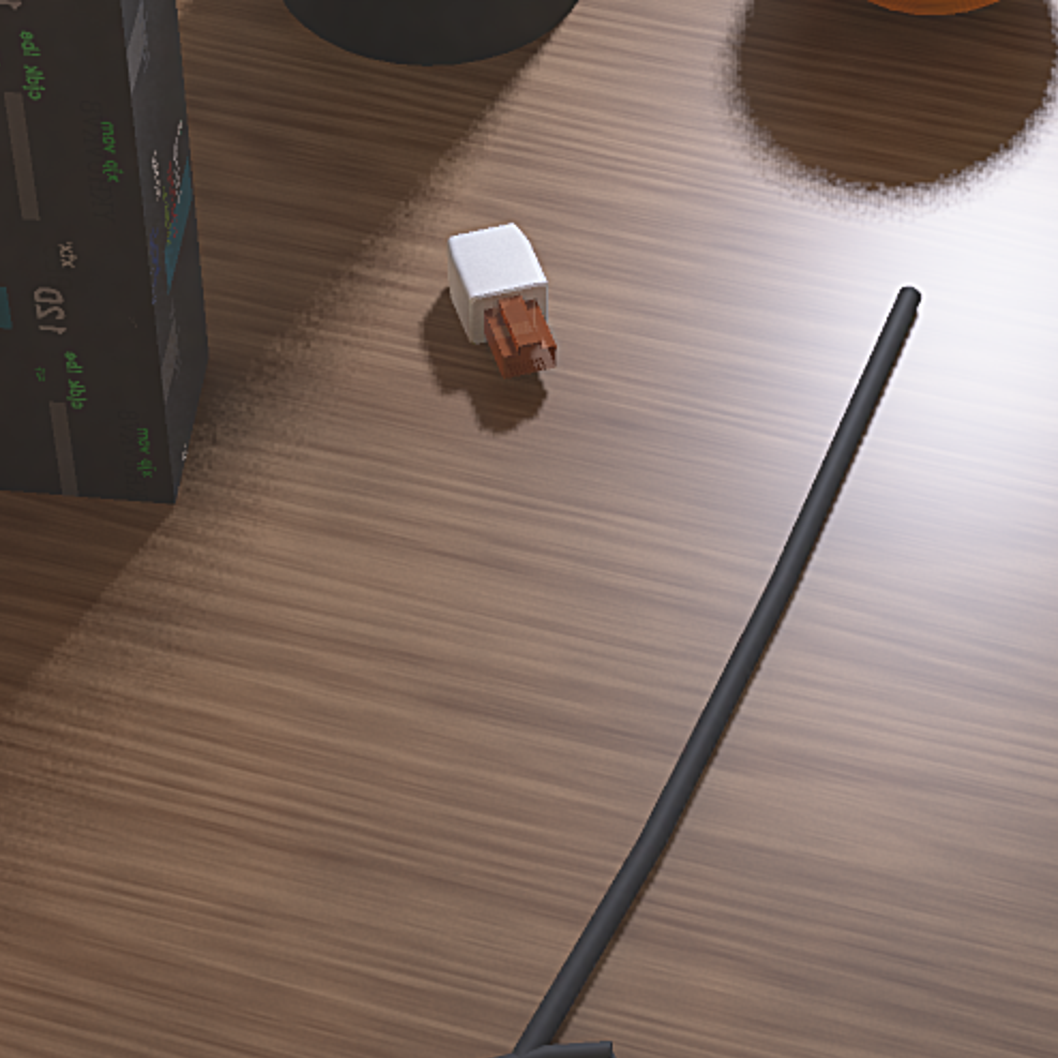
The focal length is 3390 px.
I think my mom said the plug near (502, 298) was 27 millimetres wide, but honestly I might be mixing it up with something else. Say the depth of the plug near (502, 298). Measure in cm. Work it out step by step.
Real span ≈ 2.0 cm
Edges: (456, 312), (546, 292)
Span in pixels = sqrt((546 - 456)^2 + (312 - 292)^2) = 92 px
Distance from the camera = focal length * real span / span in pixels = 3390 * 2.0 / 92 = 73.7 cm
